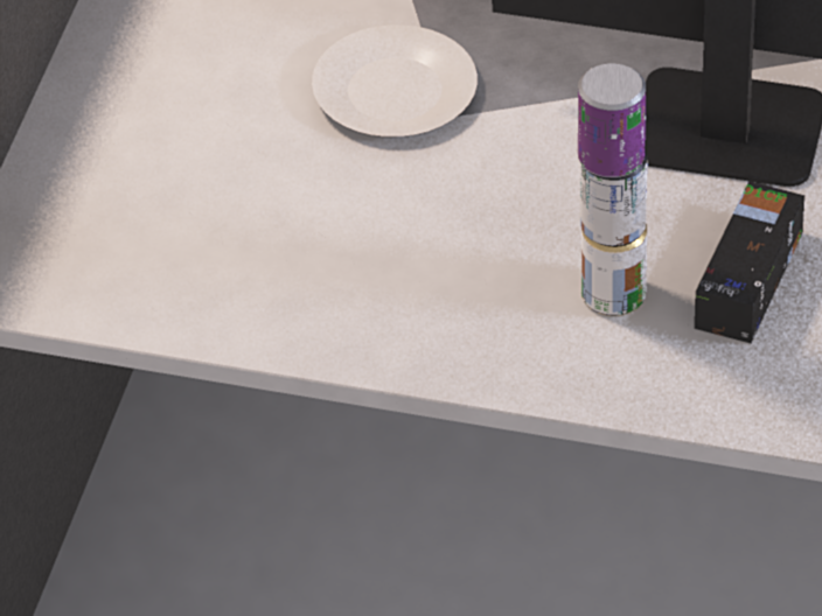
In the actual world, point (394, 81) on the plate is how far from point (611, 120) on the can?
0.56 meters
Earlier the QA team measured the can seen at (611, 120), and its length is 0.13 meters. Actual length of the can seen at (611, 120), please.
0.13 meters
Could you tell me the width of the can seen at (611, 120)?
0.08 meters
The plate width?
0.2 meters
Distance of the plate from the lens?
5.41 meters
